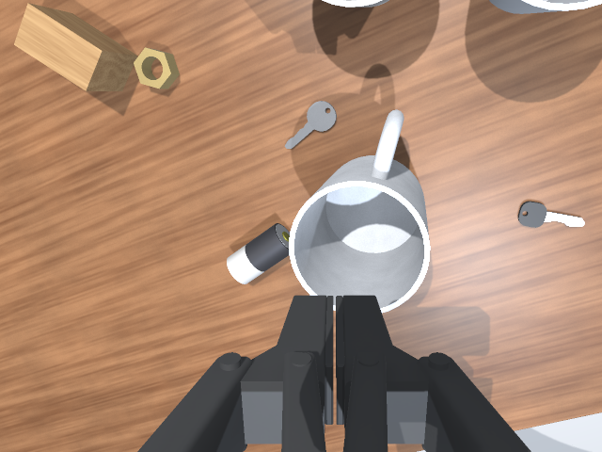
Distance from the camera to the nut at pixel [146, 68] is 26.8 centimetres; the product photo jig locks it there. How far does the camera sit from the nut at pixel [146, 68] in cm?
26.8 cm
